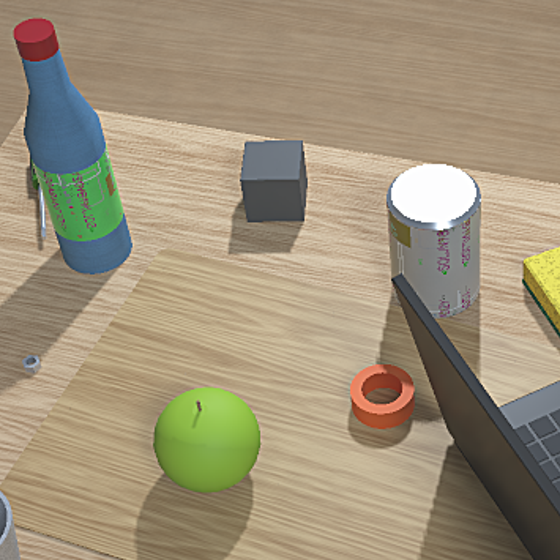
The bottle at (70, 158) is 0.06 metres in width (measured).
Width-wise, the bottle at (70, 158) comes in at 0.06 metres.
